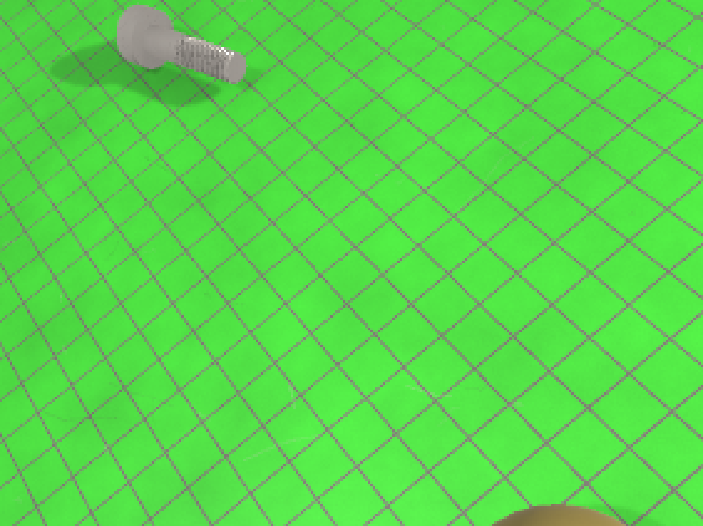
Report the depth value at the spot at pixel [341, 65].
approximately 38.9 cm
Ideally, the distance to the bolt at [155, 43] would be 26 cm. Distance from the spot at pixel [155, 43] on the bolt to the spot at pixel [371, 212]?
approximately 15.9 cm
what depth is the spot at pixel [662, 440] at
approximately 25.7 cm
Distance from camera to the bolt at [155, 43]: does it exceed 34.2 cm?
yes
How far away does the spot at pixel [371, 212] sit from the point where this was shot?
approximately 33.9 cm
